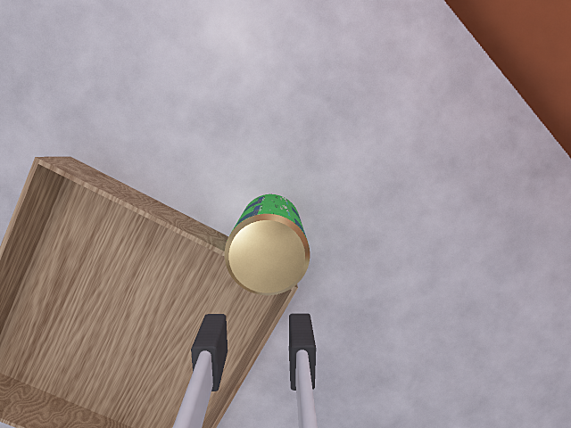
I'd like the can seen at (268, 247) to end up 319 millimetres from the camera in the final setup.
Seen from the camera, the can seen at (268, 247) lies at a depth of 233 millimetres.
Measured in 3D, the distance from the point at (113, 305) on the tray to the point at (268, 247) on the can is 247 millimetres.
